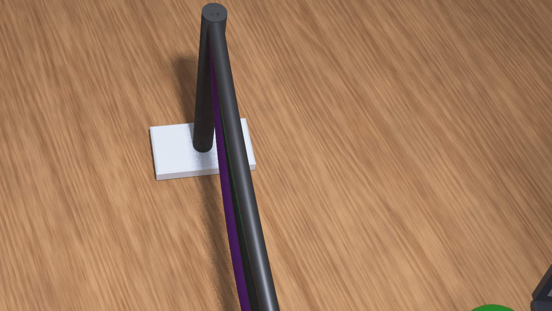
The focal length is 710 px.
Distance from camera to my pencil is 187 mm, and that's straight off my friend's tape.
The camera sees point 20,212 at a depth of 661 mm.
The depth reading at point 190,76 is 774 mm.
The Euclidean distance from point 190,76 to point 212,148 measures 106 mm.
